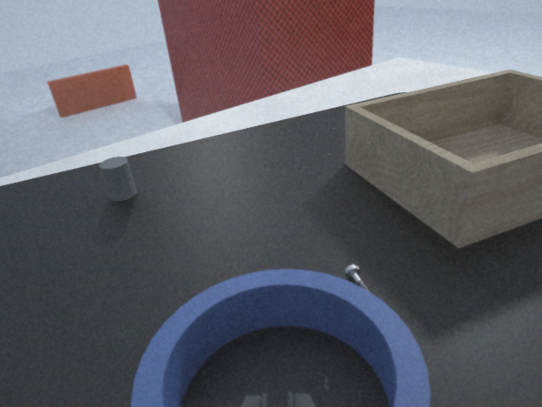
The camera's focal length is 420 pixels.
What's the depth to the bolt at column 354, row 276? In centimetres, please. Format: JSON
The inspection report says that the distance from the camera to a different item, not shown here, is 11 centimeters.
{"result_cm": 20}
